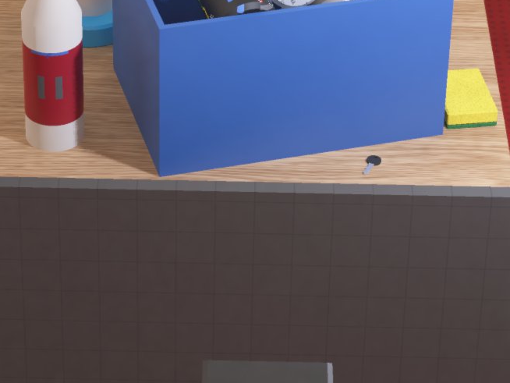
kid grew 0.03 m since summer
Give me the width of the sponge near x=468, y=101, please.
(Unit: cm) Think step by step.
Depth: about 286.1 cm
Endpoints: (446, 99), (491, 96)
Span in pixels = sqrt((491 - 446)^2 + (99 - 96)^2) = 45 px
Focal length: about 2180 px
Actual span = depth * span in pixels / focal length = 286.1 * 45 / 2180 = 5.9 cm
